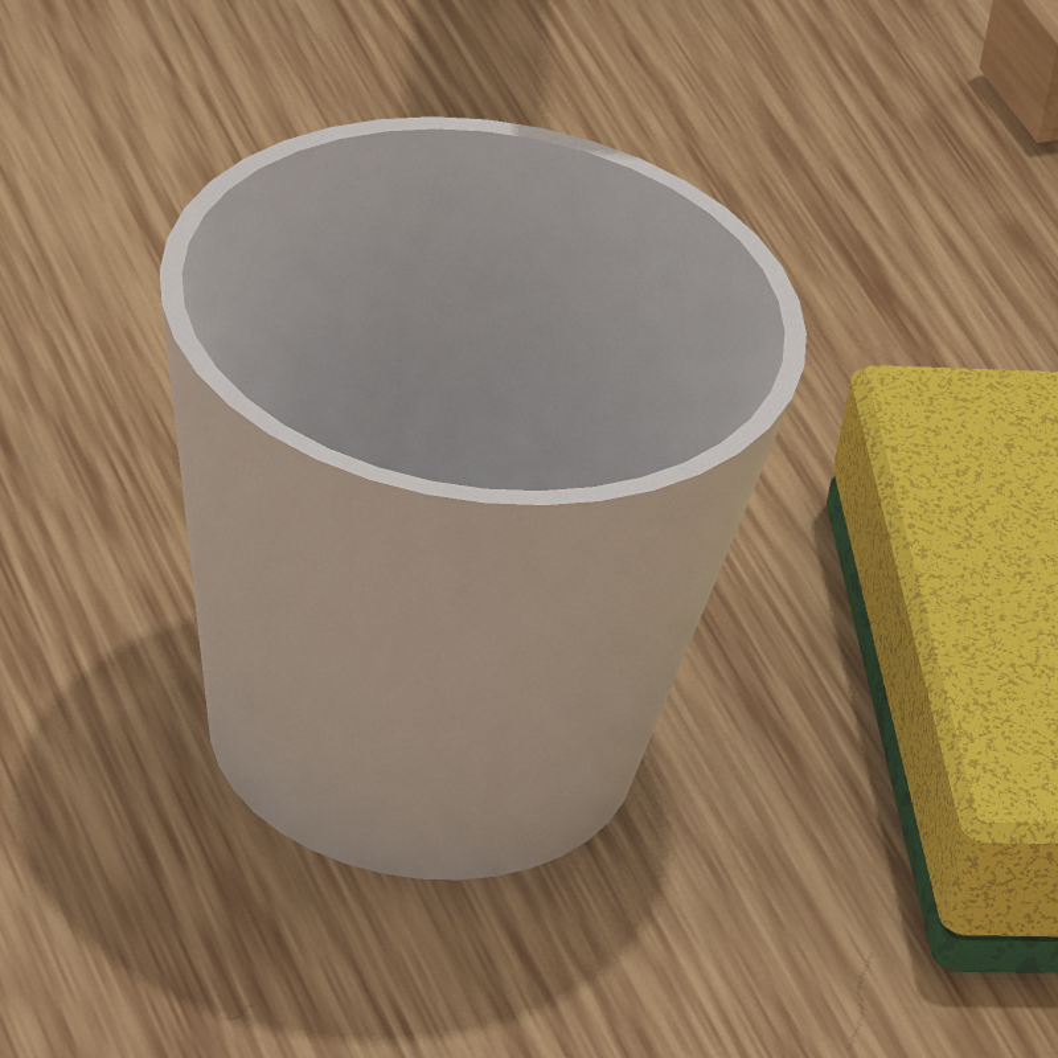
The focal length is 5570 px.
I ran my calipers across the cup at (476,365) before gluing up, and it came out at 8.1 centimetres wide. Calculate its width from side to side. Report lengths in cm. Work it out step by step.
Real size ≈ 8.1 cm (given)
Answer: 8.1 cm
